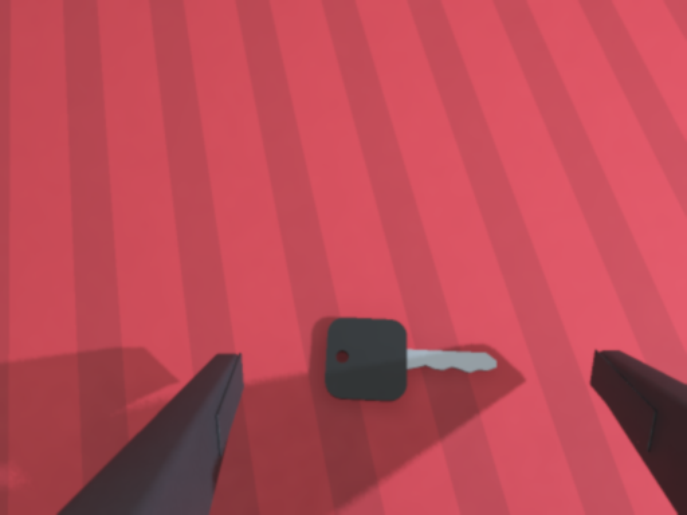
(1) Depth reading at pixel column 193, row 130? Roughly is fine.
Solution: 8 inches
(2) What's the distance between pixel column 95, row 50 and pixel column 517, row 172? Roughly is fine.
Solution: 7 inches
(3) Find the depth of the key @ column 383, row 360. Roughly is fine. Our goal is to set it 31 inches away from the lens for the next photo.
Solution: 6 inches
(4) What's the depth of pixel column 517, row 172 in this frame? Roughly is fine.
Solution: 8 inches
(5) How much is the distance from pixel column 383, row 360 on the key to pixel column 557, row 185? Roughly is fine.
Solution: 4 inches
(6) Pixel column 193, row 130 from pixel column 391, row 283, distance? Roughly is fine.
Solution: 4 inches
